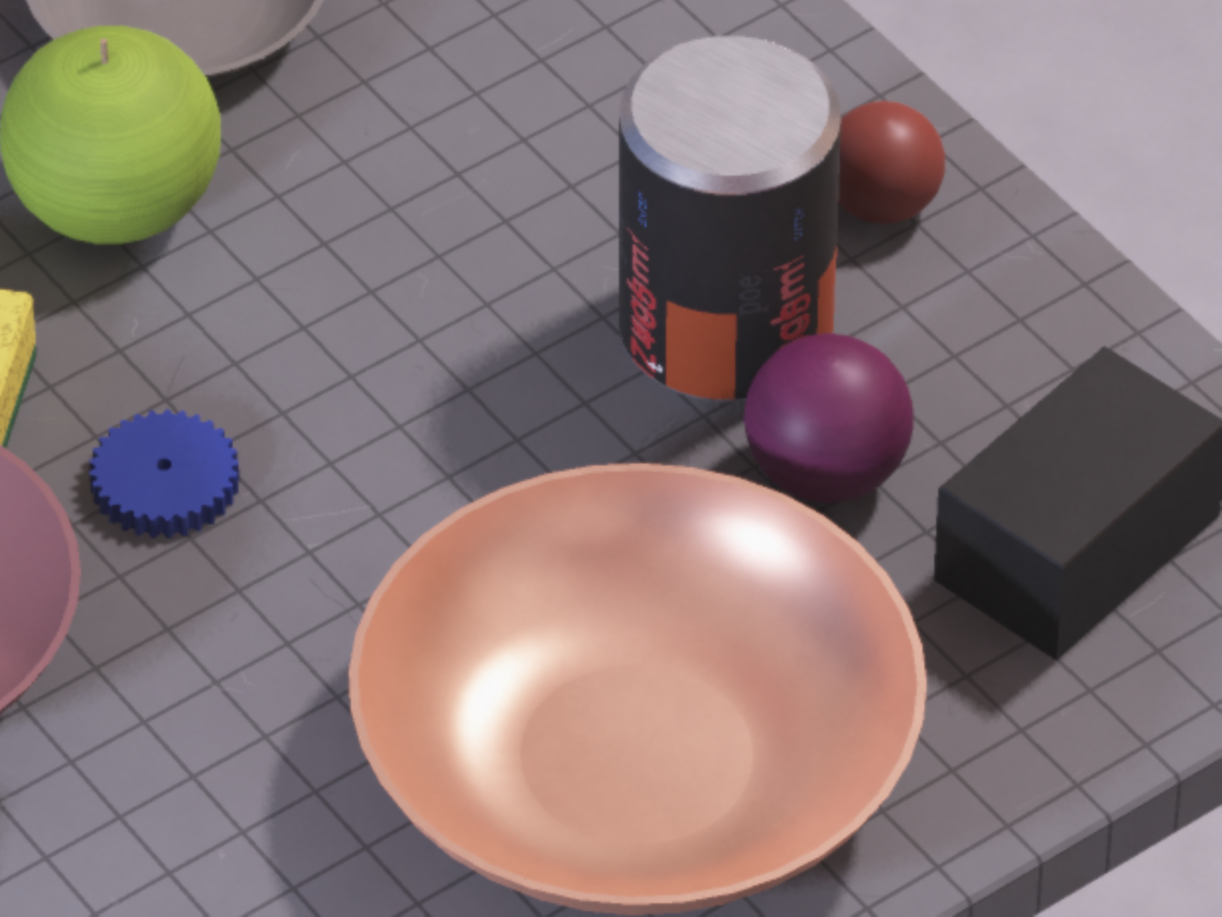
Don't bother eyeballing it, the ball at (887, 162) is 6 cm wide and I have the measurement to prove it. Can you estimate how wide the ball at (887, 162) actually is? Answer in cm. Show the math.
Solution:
Real size = 6.0 cm (from the question)
Answer: 6.0 cm
